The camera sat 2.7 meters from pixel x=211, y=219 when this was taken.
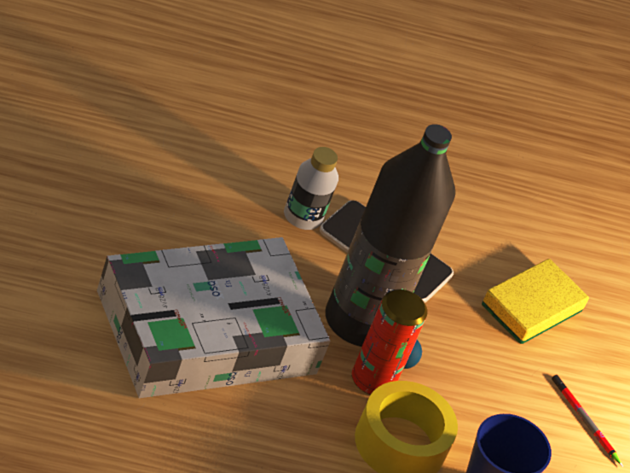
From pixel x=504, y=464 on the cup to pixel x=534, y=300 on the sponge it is 0.3 meters.
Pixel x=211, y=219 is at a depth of 2.7 meters.
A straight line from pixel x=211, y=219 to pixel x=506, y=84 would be 0.5 meters long.
